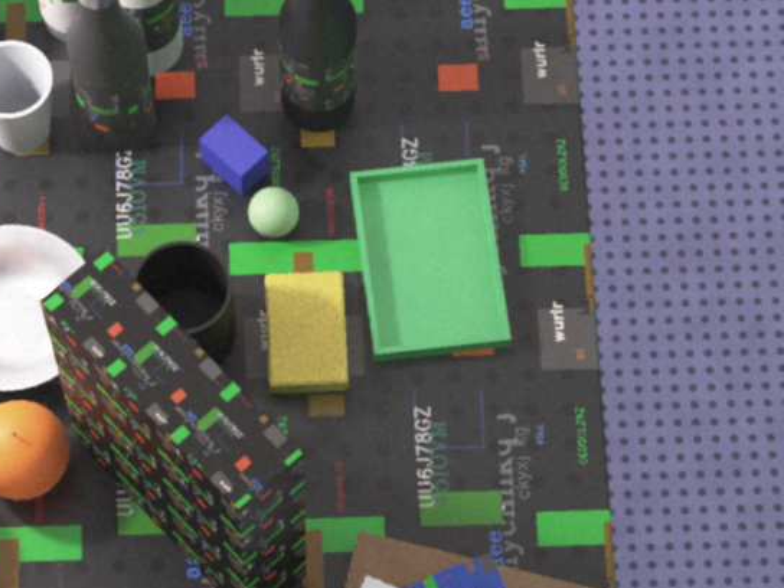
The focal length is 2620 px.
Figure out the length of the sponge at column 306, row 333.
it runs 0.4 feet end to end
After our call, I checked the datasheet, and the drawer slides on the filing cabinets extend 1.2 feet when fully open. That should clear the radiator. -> 0.4 feet.
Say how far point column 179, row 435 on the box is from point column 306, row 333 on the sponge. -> Approximately 1.3 feet.
